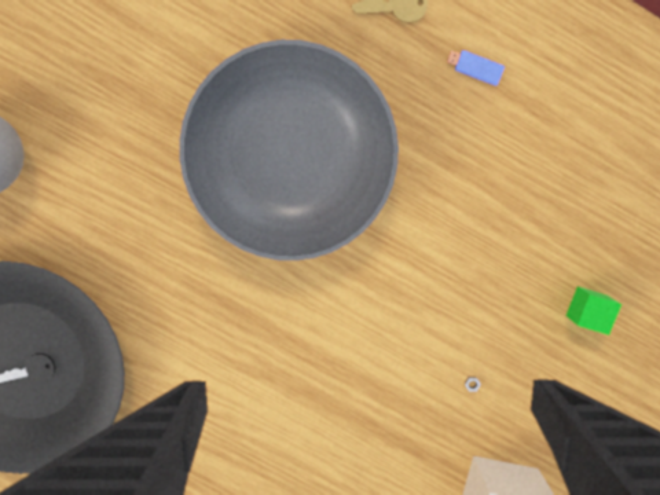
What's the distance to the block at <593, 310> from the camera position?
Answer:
I'd say 18.2 in.
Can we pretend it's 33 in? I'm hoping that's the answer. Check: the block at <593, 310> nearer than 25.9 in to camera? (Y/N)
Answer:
Y
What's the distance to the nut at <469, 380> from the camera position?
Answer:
The camera is 19.4 in from the nut at <469, 380>.
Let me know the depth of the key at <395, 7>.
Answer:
17.4 in.
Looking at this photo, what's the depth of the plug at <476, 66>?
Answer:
17.6 in or so.
